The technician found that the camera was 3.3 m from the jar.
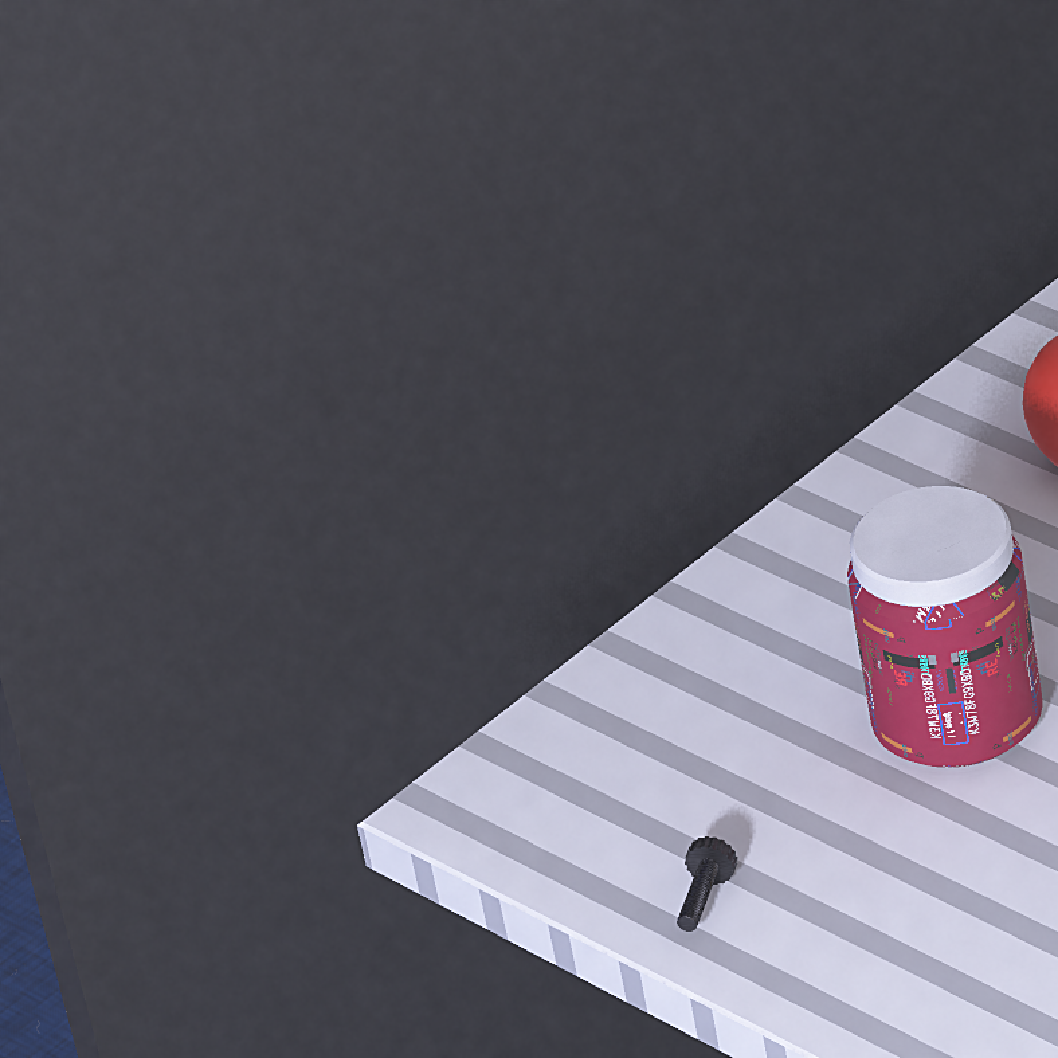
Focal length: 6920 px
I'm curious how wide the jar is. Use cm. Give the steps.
Depth ≈ 330.0 cm, as given
Opposite edges: (858, 640), (1029, 612)
Size in pixels = √((1029 - 858)² + (640 - 612)²) = 173 px
Real size = depth · size in pixels / focal length = 330.0 · 173 / 6920 = 8.2 cm
